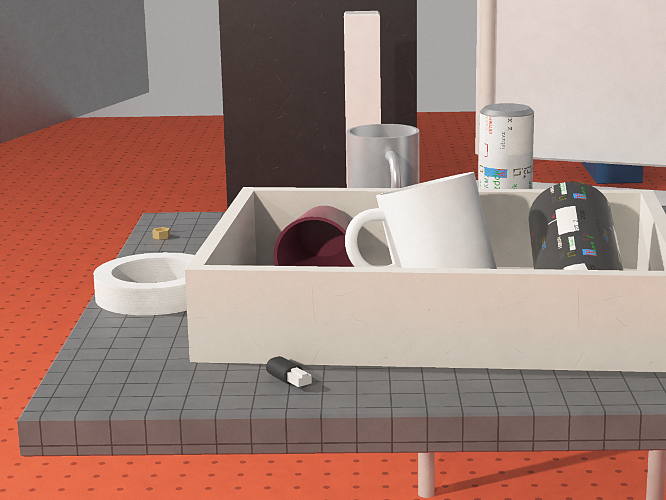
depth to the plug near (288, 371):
37.8 in
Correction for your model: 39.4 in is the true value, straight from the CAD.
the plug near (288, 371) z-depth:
39.4 in
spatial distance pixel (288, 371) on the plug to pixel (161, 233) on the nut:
17.2 in
